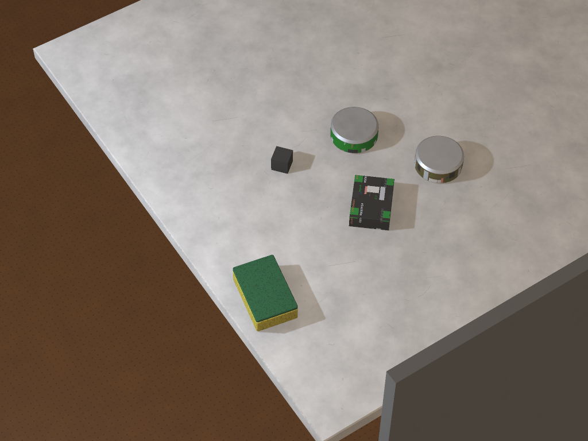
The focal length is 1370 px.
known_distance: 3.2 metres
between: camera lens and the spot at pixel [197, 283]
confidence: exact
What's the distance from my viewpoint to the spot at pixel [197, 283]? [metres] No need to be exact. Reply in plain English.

The scene depth at the spot at pixel [197, 283] is 3.2 metres.

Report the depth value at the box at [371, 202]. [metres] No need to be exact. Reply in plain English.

The box at [371, 202] has a depth from the camera of 2.3 metres.

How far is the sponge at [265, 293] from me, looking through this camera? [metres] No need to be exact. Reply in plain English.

Along the camera's viewing axis, the sponge at [265, 293] is 2.2 metres out.

